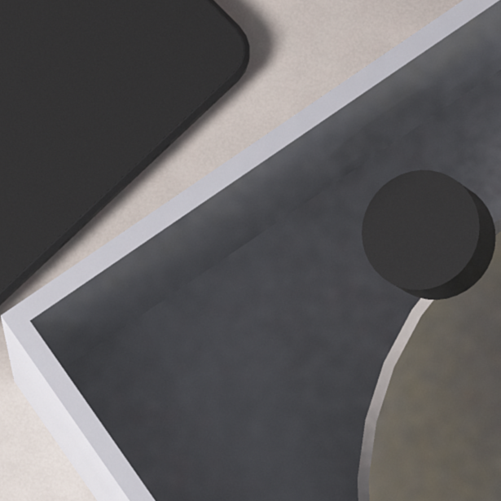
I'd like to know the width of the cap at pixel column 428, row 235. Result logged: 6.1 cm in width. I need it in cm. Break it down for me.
Actual size = 6.1 cm (given)
So the width is 6.1 cm.
